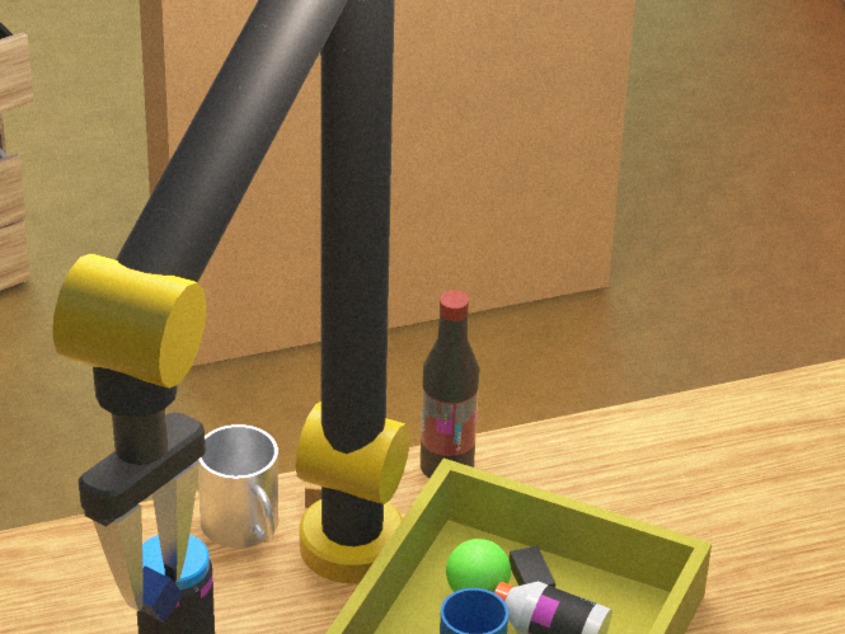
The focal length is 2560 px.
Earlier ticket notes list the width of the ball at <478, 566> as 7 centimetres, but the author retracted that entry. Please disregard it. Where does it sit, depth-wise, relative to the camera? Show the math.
Physical size: about 6.5 cm
Opposite edges: (446, 564), (510, 566)
Apparent size = sqrt((510 - 446)^2 + (566 - 564)^2) = 64 px
Depth = focal length * physical size / apparent size = 2560 * 6.5 / 64 = 260.0 cm
